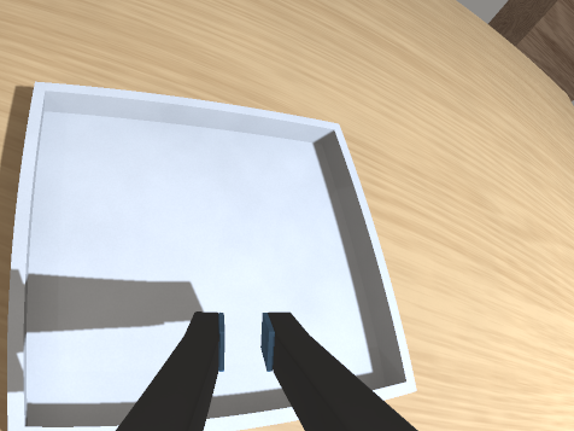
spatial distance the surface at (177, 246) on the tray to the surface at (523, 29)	75.4 inches
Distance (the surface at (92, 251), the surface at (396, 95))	10.6 inches
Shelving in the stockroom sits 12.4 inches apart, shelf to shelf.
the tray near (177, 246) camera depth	6.8 inches
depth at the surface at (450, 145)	13.4 inches
